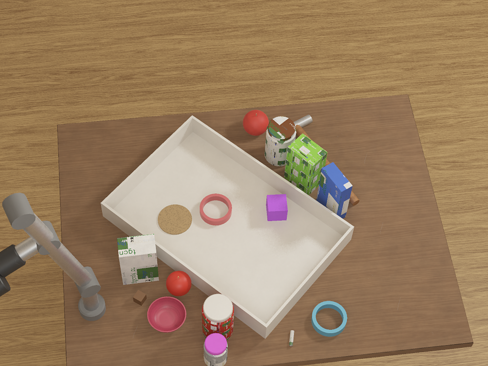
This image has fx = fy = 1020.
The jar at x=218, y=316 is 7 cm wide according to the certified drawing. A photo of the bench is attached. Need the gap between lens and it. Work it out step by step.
Actual size ≈ 7.0 cm, as given
Endpoints: (202, 317), (233, 317)
Size in pixels = 233 - 202 = 31 px
Depth = focal length × actual size / size in pixels = 1020 × 7.0 / 31 = 230.3 cm
